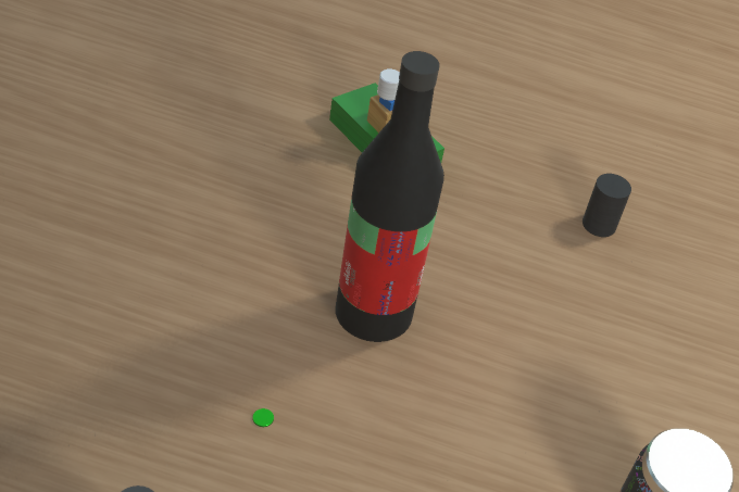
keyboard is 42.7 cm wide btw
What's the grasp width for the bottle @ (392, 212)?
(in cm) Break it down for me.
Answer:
Depth ≈ 92.9 cm
Opposite edges: (353, 189), (438, 203)
Size in pixels = sqrt((438 - 353)^2 + (203 - 189)^2) = 86 px
Focal length ≈ 1090 px
Real size = depth * size in pixels / focal length = 92.9 * 86 / 1090 = 7.3 cm
